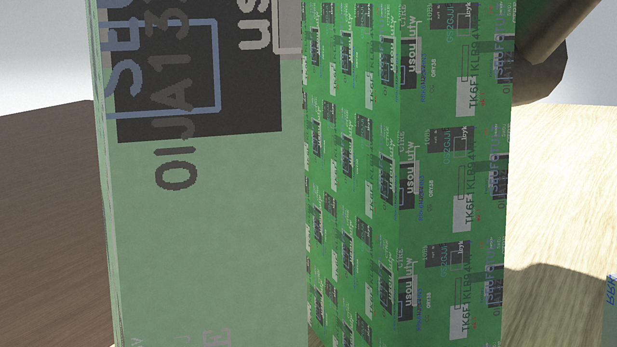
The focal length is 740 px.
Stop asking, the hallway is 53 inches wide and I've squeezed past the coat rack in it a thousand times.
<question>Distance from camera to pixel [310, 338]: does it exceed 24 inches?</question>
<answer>no</answer>
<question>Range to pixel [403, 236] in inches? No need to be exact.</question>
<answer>13 inches</answer>
